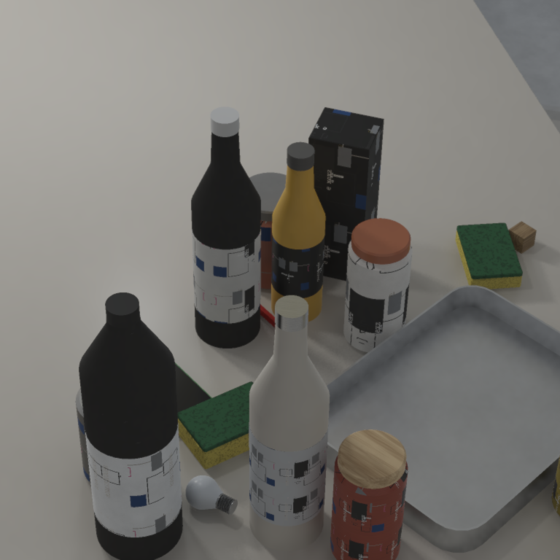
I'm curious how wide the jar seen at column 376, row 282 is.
It's about 0.07 m across.
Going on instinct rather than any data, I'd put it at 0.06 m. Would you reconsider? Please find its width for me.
Around 0.07 m, I'd say.
